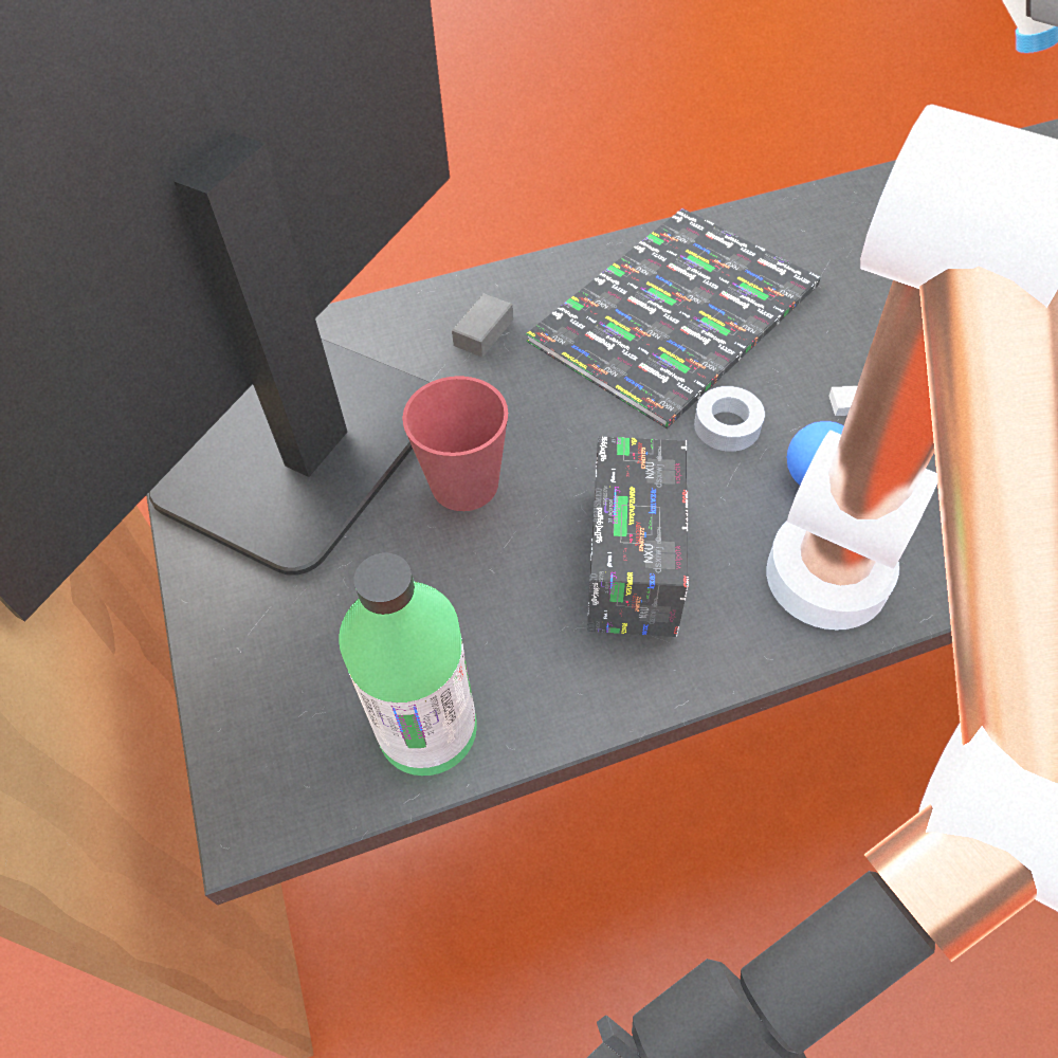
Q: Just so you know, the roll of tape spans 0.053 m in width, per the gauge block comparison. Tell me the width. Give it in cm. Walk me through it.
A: Real size: about 5.3 cm, as given
So the width is 5.3 cm.
